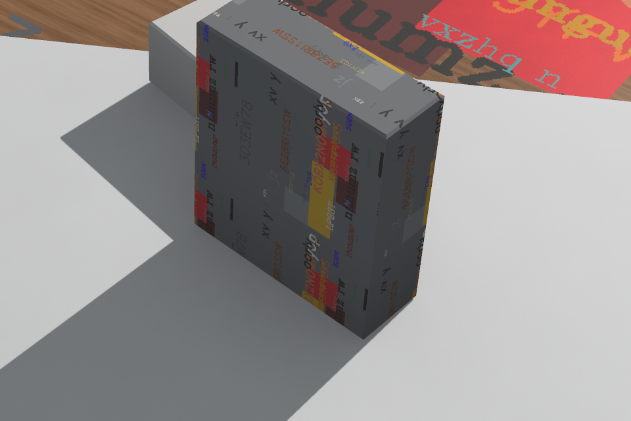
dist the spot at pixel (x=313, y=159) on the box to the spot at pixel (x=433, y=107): 3.9cm
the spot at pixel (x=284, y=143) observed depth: 51cm
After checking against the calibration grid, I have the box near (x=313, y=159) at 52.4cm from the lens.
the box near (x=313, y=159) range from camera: 52.4cm
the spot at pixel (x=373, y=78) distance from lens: 51.3cm
